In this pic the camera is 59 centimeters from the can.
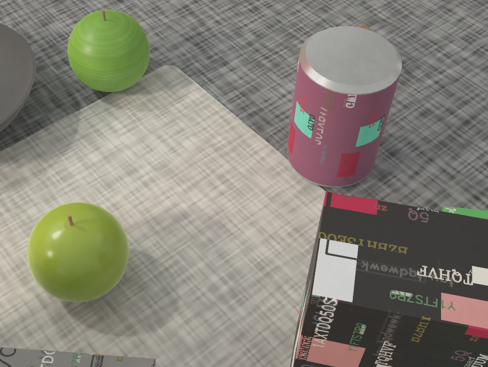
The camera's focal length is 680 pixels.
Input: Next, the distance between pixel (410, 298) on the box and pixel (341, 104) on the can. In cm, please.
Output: 24.5 cm
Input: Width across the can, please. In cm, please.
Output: 8.8 cm
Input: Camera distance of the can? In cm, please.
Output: 59 cm
